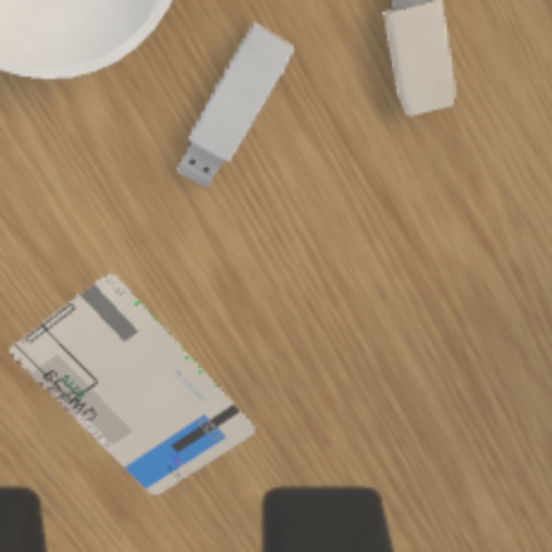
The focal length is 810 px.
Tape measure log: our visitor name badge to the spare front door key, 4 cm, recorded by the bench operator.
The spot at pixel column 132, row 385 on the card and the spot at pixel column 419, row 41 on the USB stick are 16 cm apart.
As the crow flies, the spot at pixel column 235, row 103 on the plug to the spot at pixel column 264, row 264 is 6 cm.
